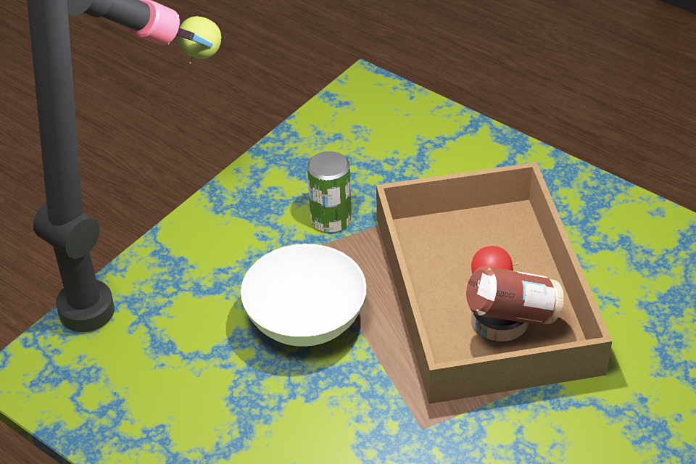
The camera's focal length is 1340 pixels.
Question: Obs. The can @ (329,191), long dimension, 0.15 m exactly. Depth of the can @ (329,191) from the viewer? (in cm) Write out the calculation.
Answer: True size = 15.0 cm (given)
Endpoints: (328, 151), (330, 232)
Apparent size = √((330 − 328)² + (232 − 151)²) = 81 px
Distance from the camera = focal length × true size ÷ apparent size = 1340 × 15.0 ÷ 81 = 248.1 cm
